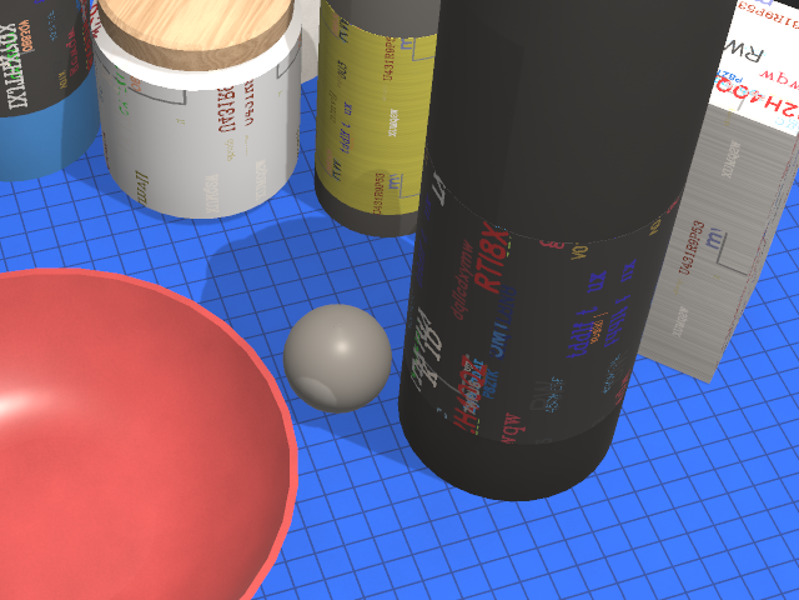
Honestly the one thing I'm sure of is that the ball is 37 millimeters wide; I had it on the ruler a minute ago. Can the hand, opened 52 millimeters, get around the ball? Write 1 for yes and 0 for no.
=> 1
